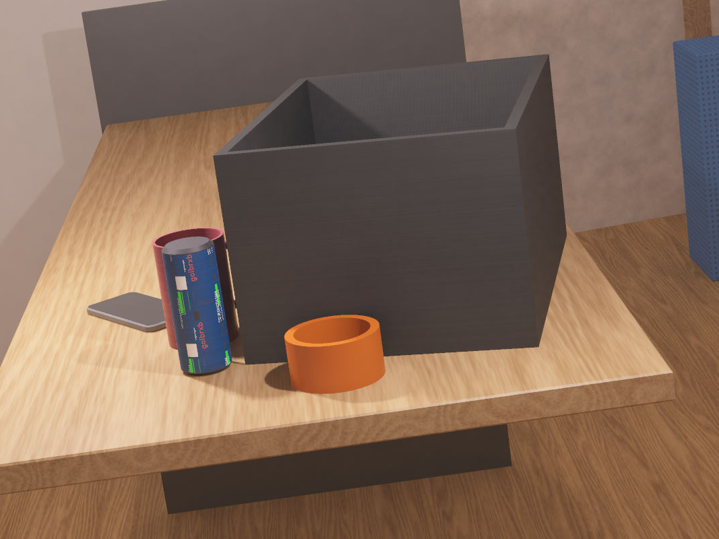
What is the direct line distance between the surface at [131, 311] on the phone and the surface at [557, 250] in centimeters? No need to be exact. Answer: My estimate is 49 cm.
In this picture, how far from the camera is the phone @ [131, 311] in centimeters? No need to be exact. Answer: I'd estimate 198 cm.
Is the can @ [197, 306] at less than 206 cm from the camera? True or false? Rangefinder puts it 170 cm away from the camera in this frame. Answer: true
